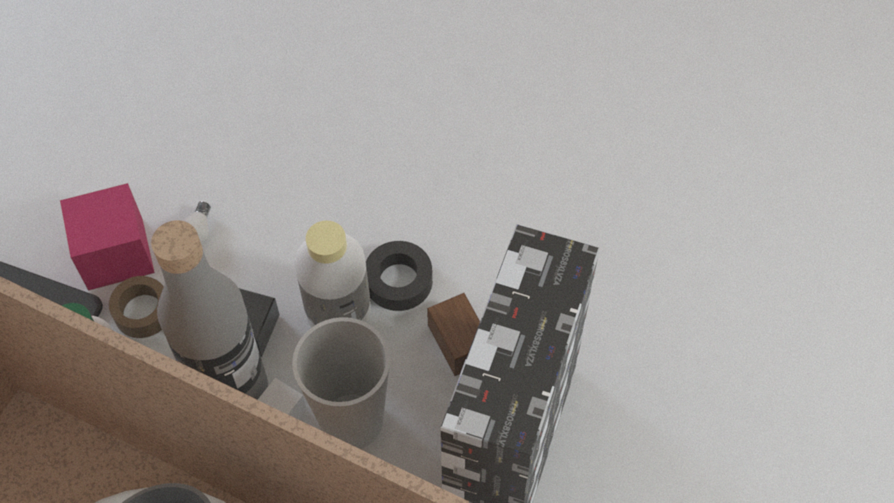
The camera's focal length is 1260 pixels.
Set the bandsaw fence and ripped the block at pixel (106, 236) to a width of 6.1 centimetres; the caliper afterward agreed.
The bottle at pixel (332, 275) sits 94.6 centimetres from the camera.
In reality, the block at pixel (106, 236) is 6.1 centimetres wide.
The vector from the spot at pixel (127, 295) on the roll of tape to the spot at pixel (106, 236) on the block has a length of 5.5 centimetres.
